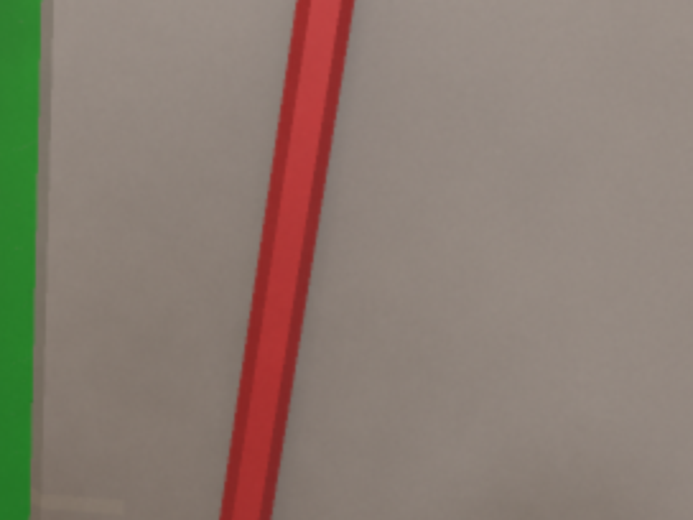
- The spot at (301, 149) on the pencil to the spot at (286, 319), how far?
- 2.3 centimetres
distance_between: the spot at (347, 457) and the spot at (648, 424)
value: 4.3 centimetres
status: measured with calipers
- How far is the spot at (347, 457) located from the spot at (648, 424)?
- 4.3 centimetres
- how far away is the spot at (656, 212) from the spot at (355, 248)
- 4.1 centimetres
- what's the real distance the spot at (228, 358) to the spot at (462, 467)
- 3.7 centimetres
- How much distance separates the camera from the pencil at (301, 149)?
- 17 centimetres
